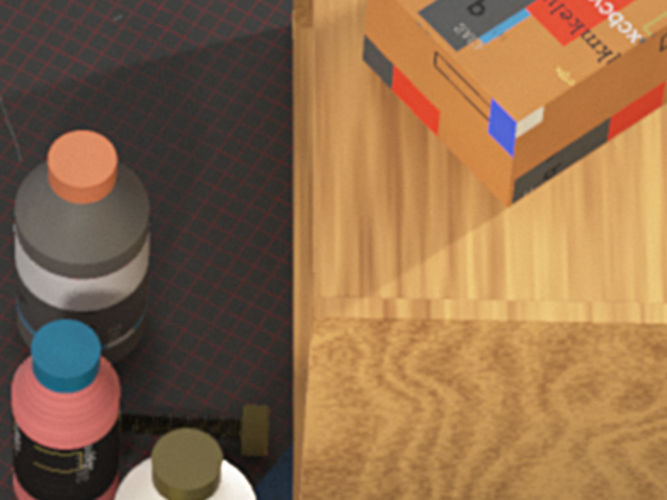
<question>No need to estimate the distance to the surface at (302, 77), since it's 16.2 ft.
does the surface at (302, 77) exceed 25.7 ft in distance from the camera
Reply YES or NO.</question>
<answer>NO</answer>
